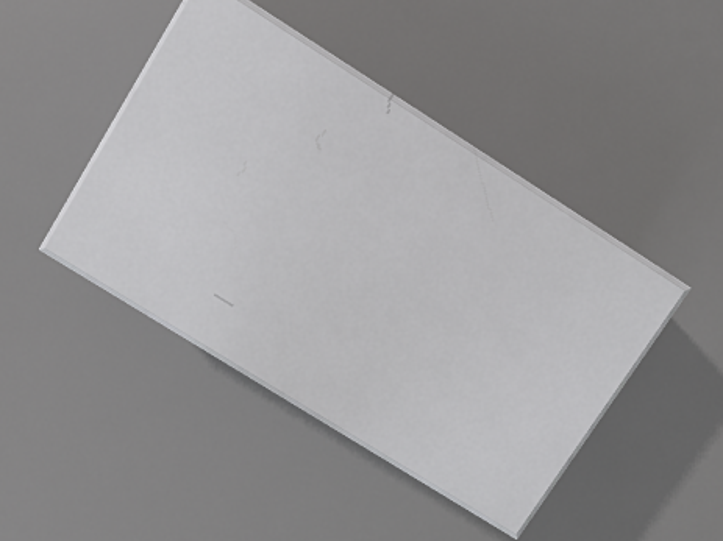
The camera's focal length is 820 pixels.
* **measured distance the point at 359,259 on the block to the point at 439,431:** 2.9 cm
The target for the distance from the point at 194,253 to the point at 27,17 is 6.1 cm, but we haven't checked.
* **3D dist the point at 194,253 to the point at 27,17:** 6.2 cm
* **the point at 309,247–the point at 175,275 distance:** 2 cm
